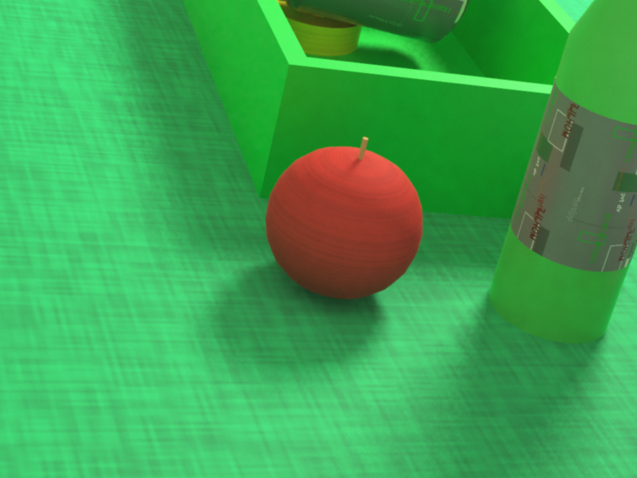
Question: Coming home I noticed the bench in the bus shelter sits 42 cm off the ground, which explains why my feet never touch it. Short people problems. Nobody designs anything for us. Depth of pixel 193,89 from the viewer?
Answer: Roughly 88.1 cm.

